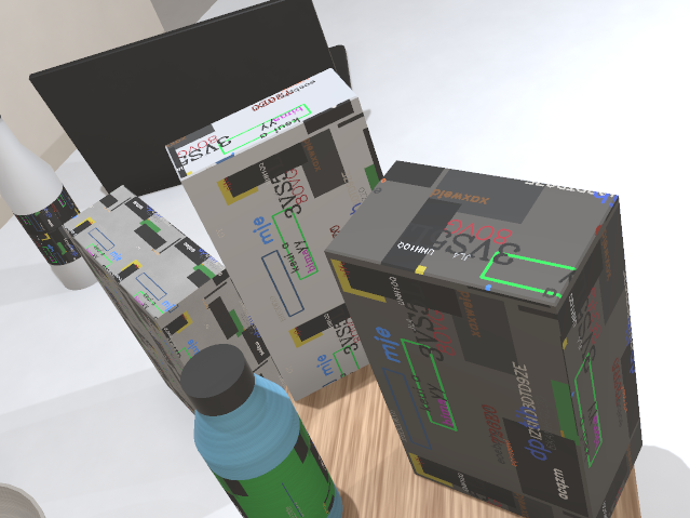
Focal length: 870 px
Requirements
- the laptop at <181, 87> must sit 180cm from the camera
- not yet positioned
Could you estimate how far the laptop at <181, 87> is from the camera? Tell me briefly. The laptop at <181, 87> is at a depth of 97.9cm.
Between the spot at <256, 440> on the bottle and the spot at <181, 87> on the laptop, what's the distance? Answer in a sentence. Measured point to point, the spot at <256, 440> on the bottle and the spot at <181, 87> on the laptop are 67.2cm apart.
